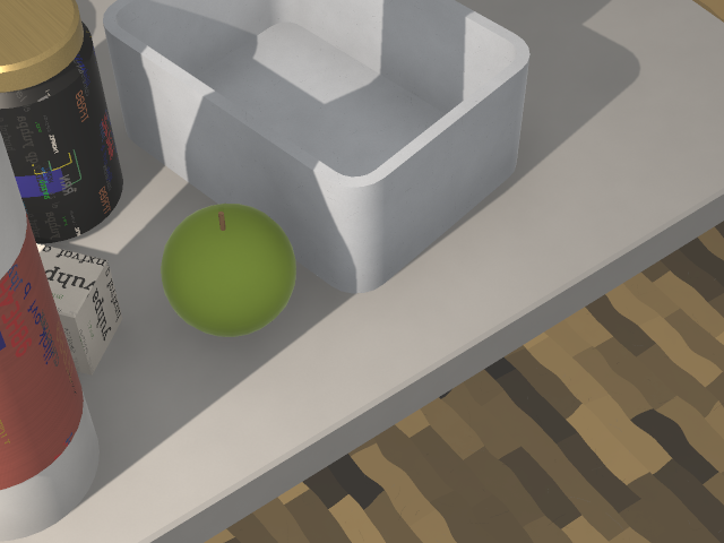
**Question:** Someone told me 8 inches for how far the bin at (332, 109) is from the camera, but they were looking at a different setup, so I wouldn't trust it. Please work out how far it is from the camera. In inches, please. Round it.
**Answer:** 27 inches

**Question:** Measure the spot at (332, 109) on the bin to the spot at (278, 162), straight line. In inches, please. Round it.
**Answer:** 5 inches

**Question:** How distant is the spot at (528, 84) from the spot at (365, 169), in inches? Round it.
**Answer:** 5 inches

